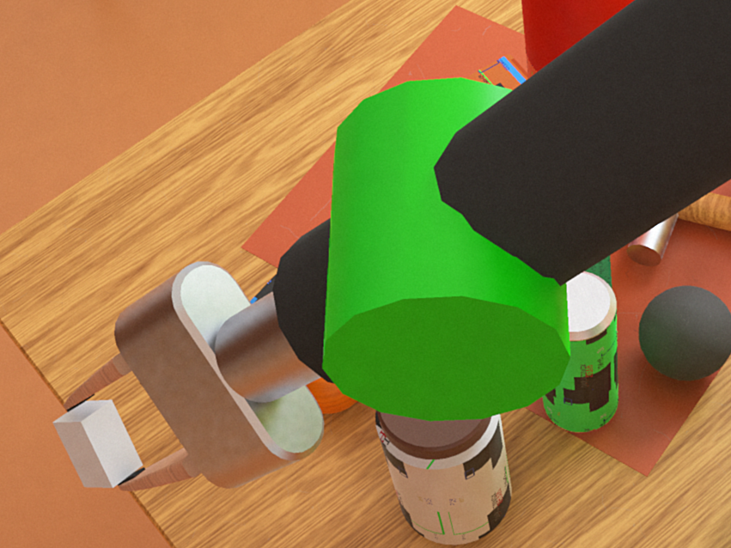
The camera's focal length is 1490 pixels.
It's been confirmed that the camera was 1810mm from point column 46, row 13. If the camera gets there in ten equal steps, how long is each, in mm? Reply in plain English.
It works out to 181mm.
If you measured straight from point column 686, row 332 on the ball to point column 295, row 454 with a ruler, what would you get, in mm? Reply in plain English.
It comes to 295mm.
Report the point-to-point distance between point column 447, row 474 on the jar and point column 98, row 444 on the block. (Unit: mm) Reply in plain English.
I get 169mm.
